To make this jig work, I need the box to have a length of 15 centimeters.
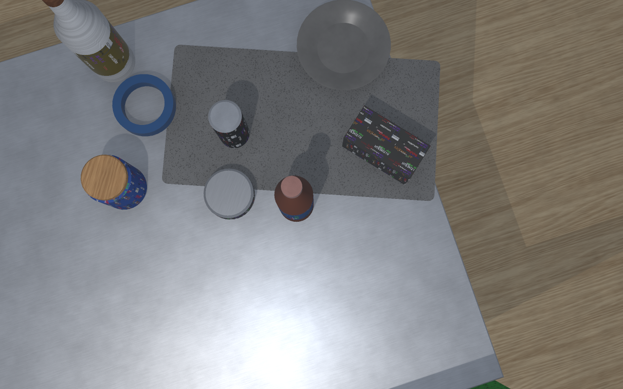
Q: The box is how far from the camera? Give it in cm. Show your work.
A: Physical span ≈ 12.7 cm
Opposite edges: (352, 124), (417, 165)
Span in pixels = √((417 - 352)² + (165 - 124)²) = 77 px
Focal length ≈ 690 px
Distance from the camera = focal length × physical span / span in pixels = 690 × 12.7 / 77 = 113.8 cm
